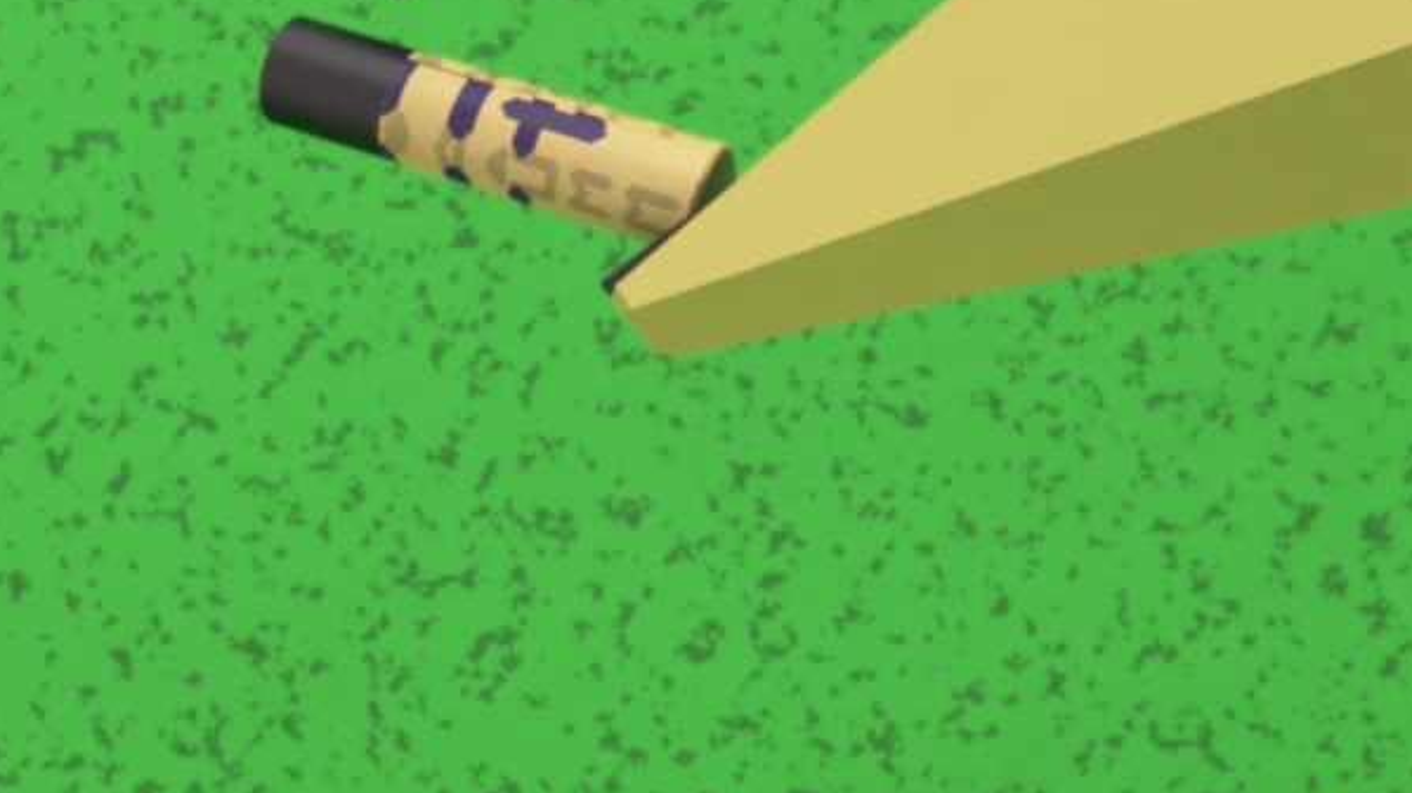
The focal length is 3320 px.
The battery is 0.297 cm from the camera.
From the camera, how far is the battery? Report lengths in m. That 0.297 cm doesn't fit this picture. I'd estimate 0.297 meters.
